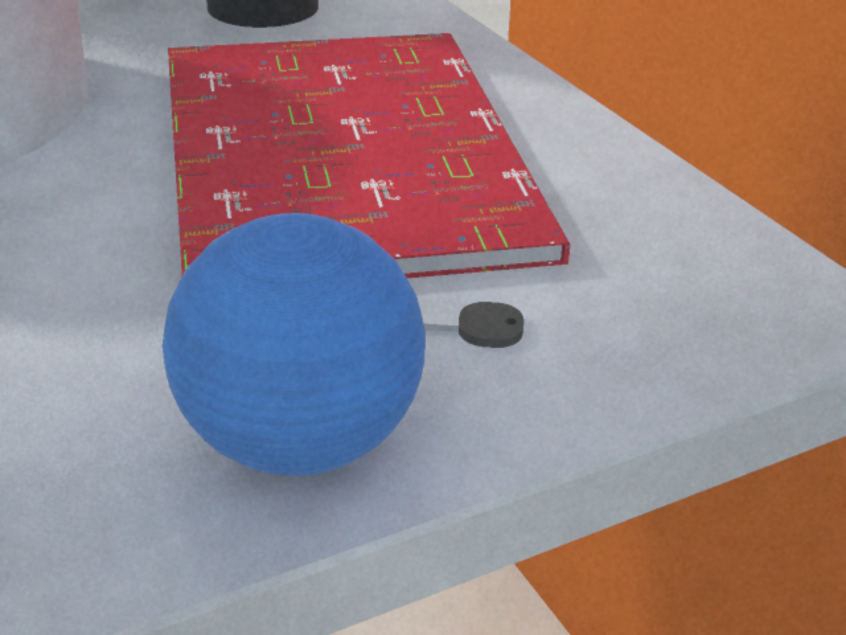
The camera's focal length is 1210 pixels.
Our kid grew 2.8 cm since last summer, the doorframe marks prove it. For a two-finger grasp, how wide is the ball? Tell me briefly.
That'd be about 7 cm.
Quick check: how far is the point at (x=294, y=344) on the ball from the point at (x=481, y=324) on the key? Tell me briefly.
Just about 11.6 cm.
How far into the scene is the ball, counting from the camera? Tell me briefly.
30.3 cm or so.
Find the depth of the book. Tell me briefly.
Maybe 49.6 cm.
